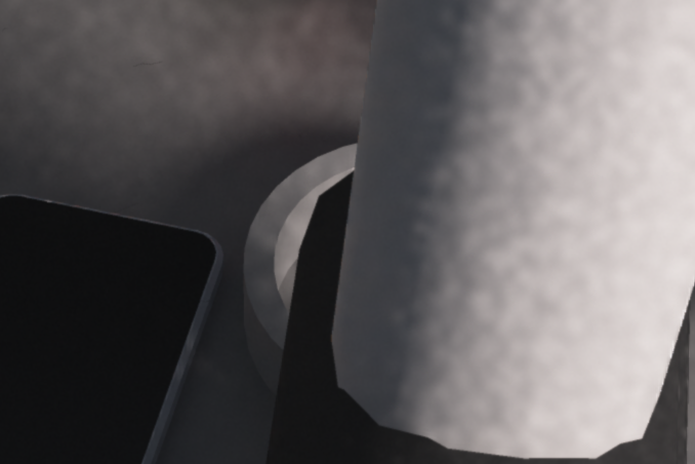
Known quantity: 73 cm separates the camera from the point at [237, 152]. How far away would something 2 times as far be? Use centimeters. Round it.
146 cm
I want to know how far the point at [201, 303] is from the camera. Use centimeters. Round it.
68 cm
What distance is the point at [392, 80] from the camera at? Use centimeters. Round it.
43 cm
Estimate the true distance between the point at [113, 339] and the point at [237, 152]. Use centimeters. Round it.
8 cm
